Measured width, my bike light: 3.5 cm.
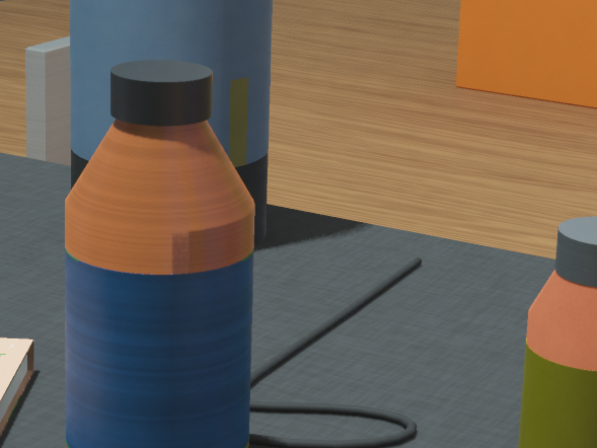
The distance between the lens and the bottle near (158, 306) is 52.5 cm.
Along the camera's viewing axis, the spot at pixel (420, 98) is 377.4 cm out.
